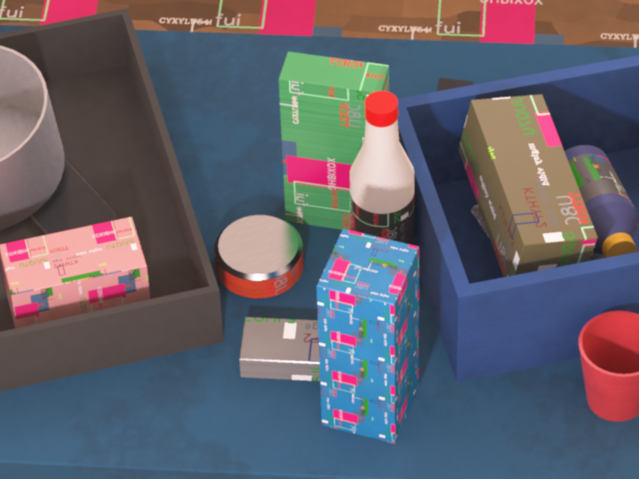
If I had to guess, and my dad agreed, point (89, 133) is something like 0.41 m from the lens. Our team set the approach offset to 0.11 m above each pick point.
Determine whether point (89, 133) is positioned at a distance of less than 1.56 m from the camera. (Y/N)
N
